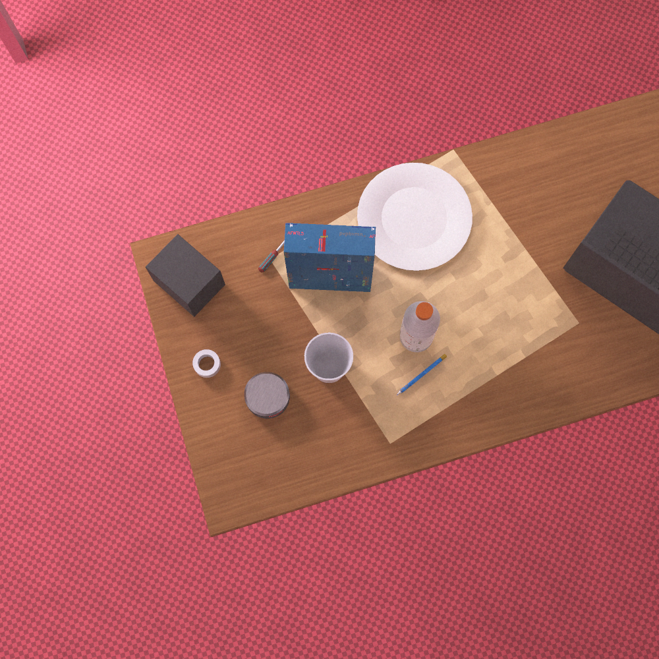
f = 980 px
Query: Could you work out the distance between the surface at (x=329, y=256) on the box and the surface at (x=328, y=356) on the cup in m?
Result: 0.24 meters
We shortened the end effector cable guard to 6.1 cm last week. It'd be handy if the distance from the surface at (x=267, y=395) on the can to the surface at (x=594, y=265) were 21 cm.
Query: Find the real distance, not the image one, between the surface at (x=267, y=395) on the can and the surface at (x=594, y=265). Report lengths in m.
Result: 0.65 meters
